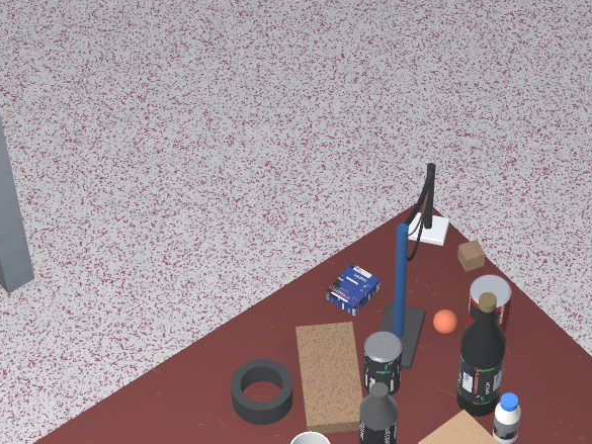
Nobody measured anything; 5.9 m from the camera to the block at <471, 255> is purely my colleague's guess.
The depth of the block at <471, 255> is 3.56 m.
